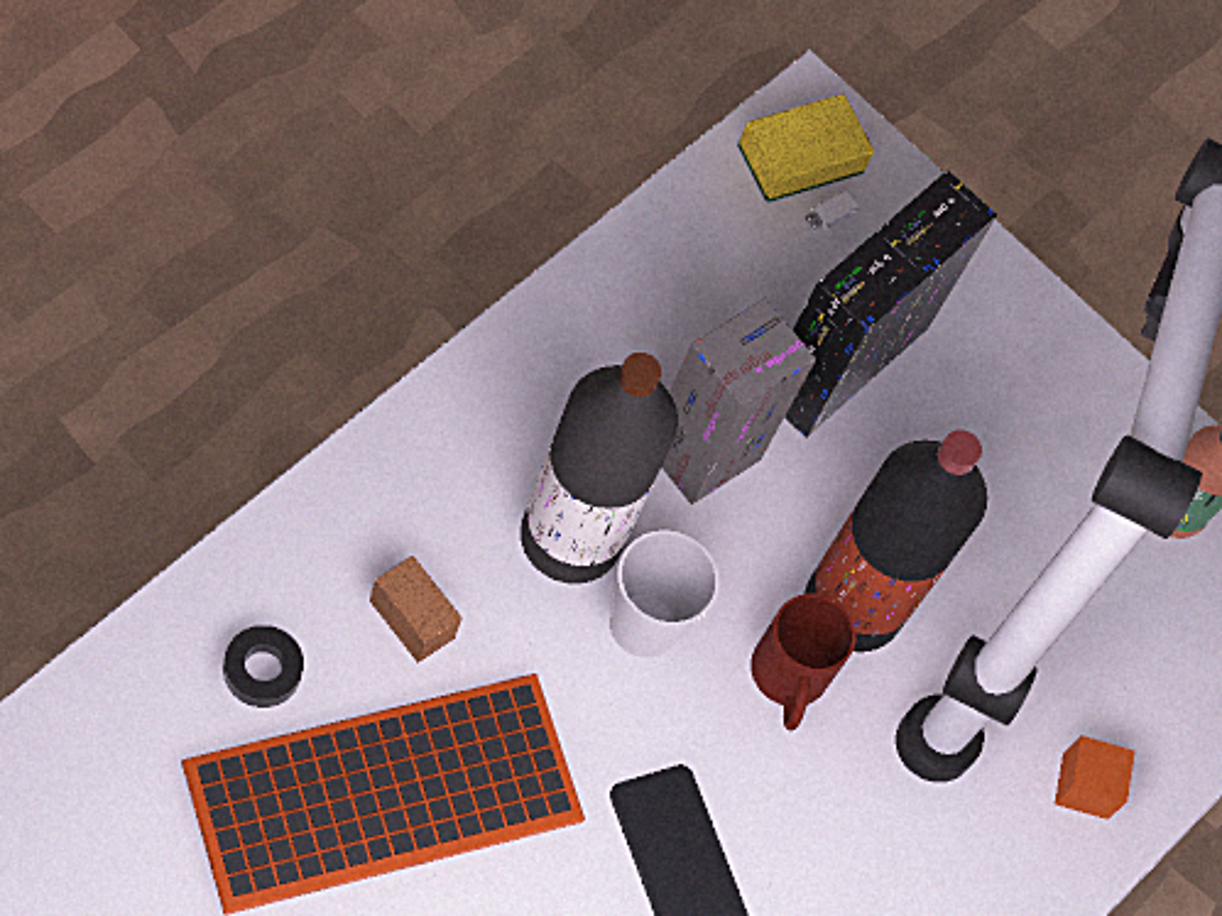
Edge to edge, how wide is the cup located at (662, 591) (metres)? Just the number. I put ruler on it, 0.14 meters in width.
0.14
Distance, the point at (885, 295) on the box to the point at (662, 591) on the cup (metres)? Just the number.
0.4
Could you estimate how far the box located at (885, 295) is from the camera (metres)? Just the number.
3
